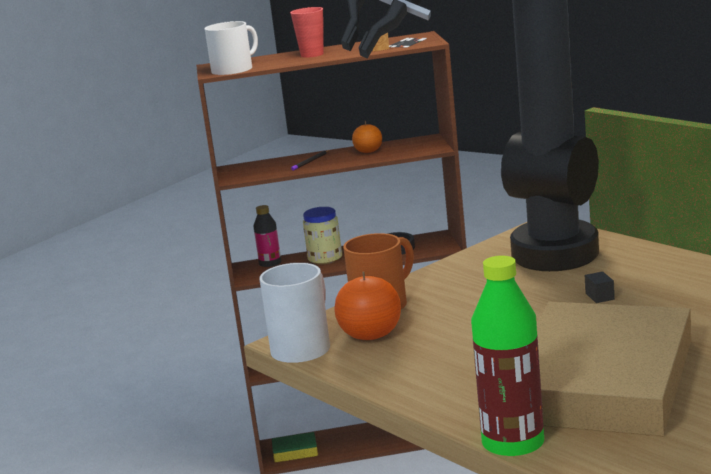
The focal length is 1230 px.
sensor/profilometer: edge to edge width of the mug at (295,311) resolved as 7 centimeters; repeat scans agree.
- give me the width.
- 7 centimeters.
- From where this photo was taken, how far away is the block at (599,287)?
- Approx. 150 centimeters.
